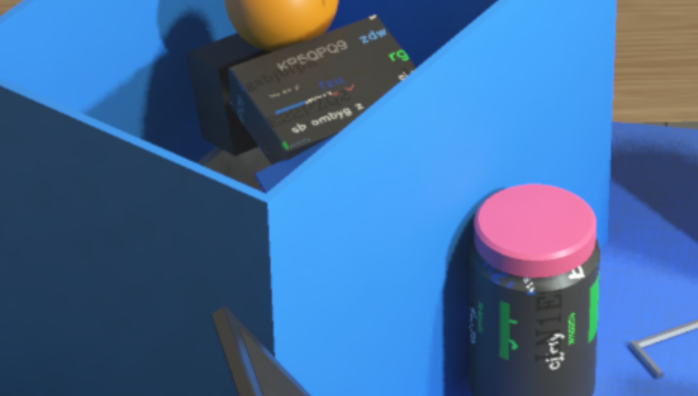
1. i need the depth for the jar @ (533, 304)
approx. 5 ft
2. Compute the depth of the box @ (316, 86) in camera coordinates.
approx. 5.1 ft
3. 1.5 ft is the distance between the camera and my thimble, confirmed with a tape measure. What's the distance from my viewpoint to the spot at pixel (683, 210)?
approx. 5.7 ft
